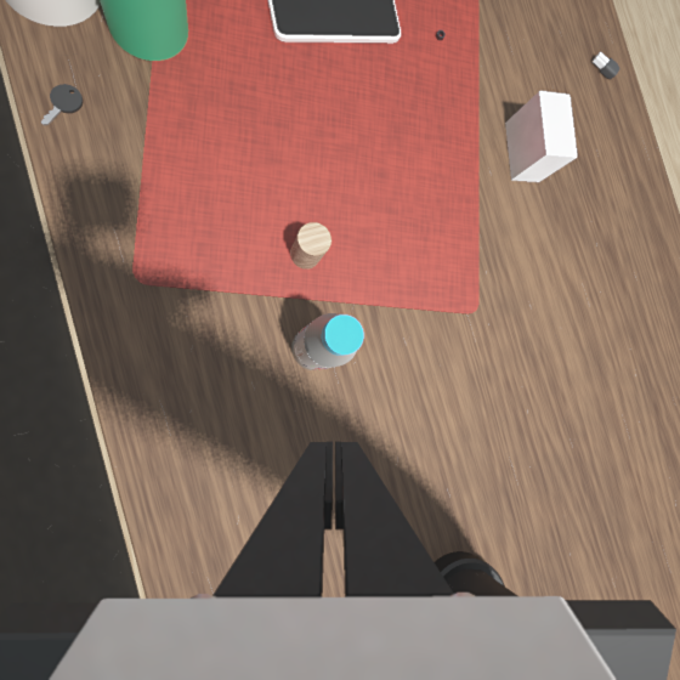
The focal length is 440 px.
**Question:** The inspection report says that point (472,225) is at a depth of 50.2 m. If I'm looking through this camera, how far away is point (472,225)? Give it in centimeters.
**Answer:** That 50.2 m doesn't fit this picture. I'd estimate 50.2 cm.

